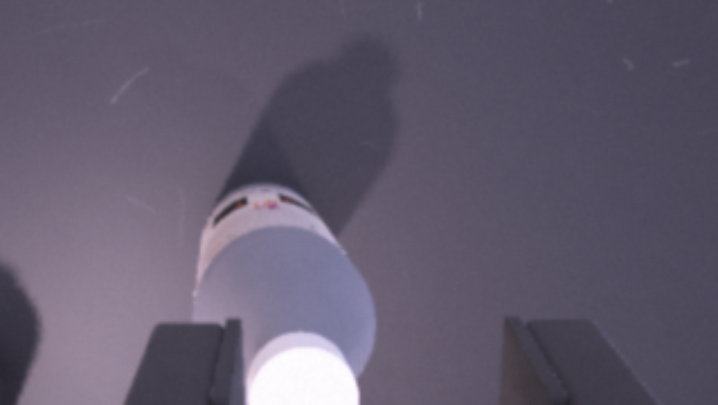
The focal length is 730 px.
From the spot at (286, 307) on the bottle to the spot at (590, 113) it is 25.9 centimeters.
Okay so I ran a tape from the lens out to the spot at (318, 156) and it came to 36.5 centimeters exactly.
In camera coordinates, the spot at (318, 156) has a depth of 36.5 centimeters.
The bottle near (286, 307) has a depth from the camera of 21.2 centimeters.
